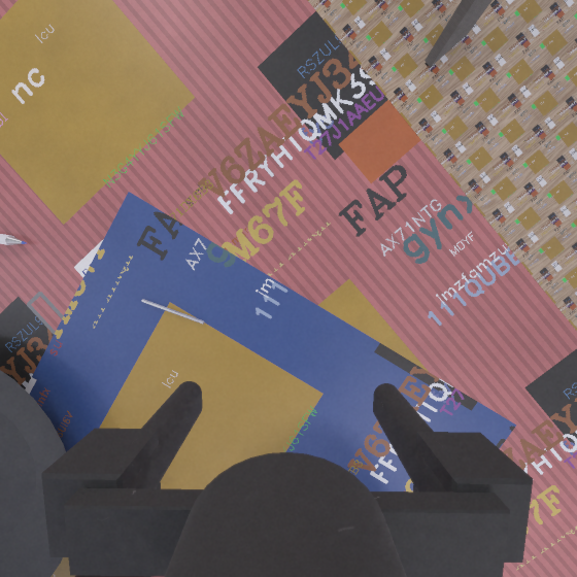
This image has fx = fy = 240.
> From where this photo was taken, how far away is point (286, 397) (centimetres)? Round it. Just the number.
22
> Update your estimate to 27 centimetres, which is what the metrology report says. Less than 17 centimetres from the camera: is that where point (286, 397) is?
Nope
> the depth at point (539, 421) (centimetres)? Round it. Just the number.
26
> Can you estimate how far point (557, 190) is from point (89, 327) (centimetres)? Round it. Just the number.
197
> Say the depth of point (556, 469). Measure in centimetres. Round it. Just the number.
27
